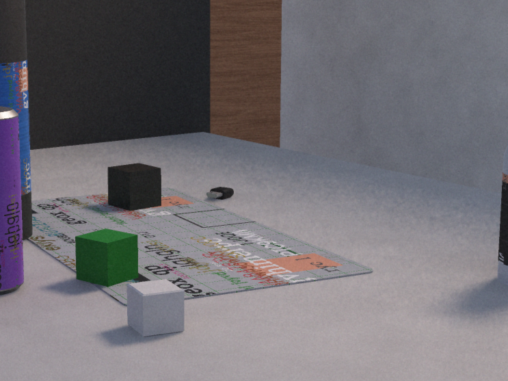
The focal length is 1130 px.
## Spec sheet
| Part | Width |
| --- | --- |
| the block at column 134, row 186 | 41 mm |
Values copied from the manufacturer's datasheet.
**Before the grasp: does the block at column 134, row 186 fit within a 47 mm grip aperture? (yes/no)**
Yes

